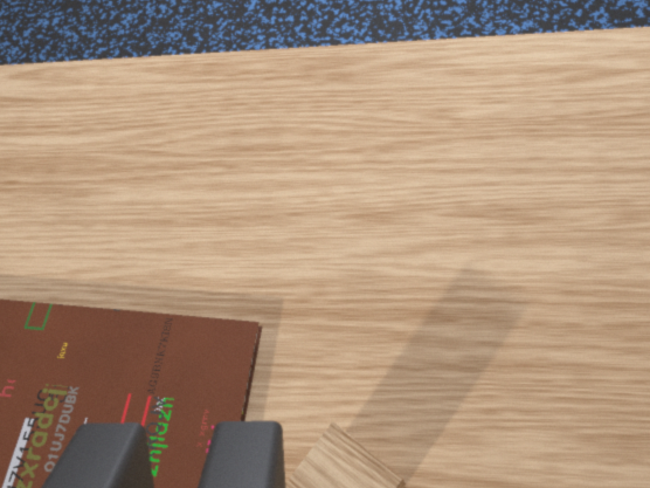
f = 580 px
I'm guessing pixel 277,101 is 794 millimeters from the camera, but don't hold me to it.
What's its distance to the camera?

411 millimeters.

